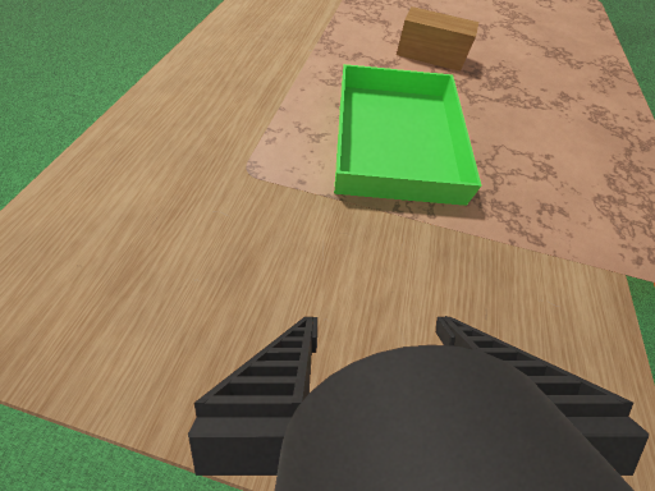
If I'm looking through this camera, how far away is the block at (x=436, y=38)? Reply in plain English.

Close to 35.4 cm.

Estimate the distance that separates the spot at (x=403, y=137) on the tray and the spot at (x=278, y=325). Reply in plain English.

About 22.7 cm, straight-line.

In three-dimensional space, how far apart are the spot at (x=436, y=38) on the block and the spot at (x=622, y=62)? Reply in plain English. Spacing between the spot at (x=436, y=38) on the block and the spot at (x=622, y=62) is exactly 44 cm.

You said it's 44 cm.

